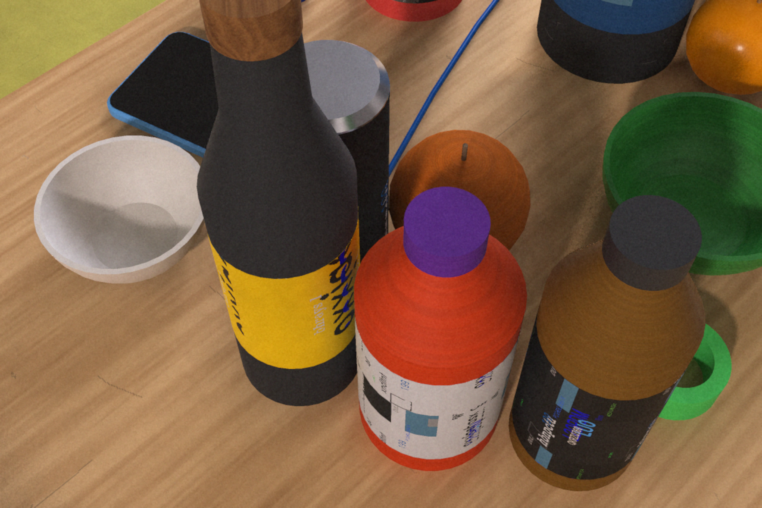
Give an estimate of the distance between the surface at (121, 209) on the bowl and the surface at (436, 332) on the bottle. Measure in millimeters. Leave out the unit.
240
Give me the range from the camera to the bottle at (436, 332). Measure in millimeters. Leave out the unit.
344
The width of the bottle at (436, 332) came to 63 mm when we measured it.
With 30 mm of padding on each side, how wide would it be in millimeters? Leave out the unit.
123
